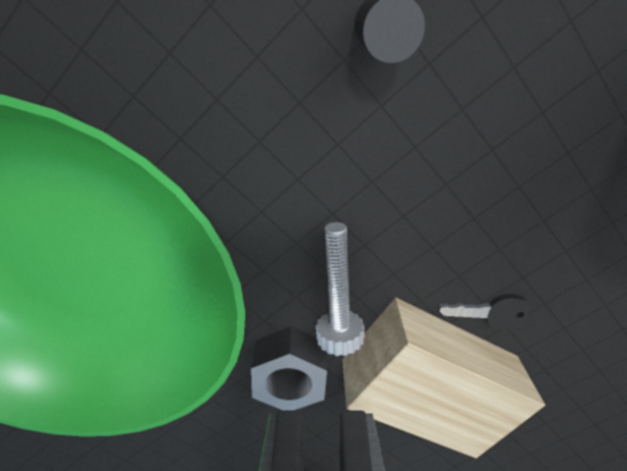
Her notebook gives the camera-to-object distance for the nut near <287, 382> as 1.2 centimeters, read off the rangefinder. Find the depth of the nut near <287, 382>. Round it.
That 1.2 centimeters doesn't fit this picture. I'd estimate 23 centimeters.
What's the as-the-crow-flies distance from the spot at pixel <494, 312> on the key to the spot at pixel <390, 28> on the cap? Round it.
15 centimeters
